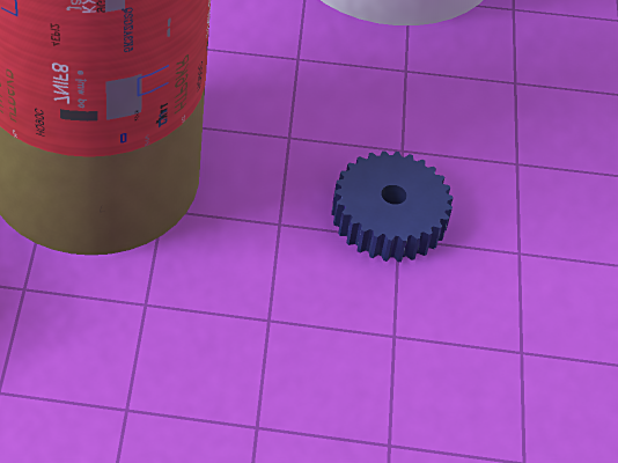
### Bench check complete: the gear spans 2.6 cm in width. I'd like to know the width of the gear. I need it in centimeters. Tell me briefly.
The width of the gear is 2.6 cm.

